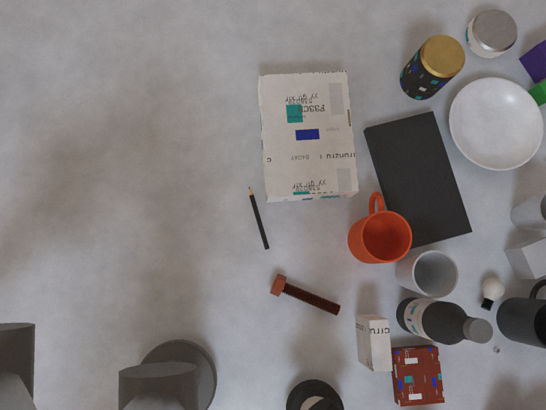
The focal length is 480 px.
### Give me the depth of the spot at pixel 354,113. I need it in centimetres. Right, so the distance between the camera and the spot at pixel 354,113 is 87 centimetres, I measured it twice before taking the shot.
Using the given value, 87 centimetres.

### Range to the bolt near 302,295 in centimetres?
Depth: 79.5 centimetres.

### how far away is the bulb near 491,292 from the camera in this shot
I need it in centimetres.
The depth is 81.1 centimetres.

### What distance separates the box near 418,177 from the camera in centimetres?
That's 83.8 centimetres.

